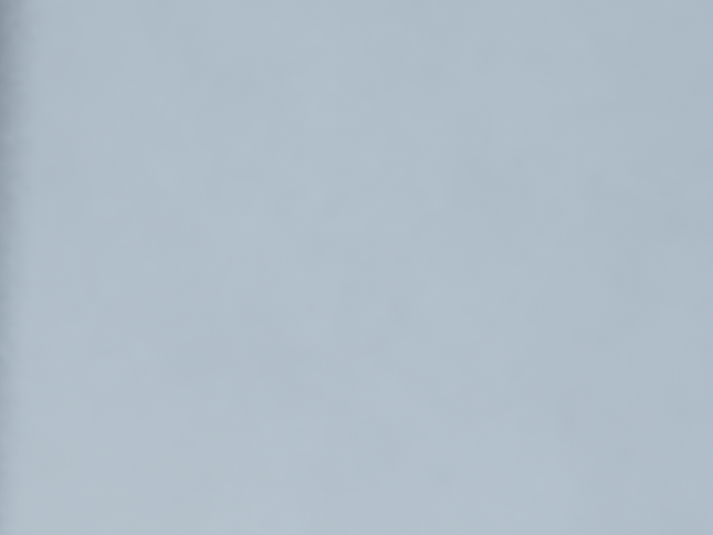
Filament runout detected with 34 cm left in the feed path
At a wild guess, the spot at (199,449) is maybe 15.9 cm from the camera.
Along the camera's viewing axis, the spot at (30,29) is 82.3 cm out.
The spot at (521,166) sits 82.4 cm from the camera.
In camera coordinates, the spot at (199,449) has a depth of 76.9 cm.
